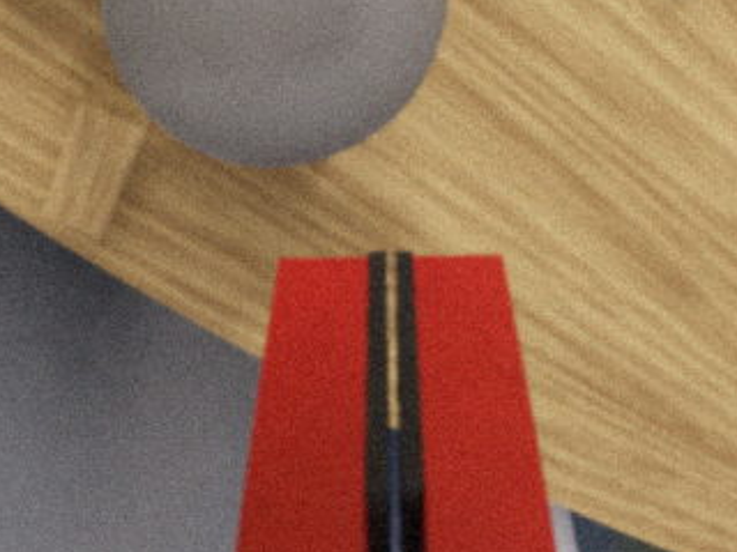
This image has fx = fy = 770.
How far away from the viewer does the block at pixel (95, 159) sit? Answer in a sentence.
Along the camera's viewing axis, the block at pixel (95, 159) is 0.185 metres out.
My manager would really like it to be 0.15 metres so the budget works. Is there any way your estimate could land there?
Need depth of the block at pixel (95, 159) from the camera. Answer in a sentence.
The distance from the camera to the block at pixel (95, 159) is 0.185 metres.
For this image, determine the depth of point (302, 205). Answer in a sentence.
Seen from the camera, point (302, 205) lies at a depth of 0.211 metres.
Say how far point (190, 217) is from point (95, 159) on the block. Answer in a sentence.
The 3D distance between point (95, 159) on the block and point (190, 217) comes to 0.036 metres.
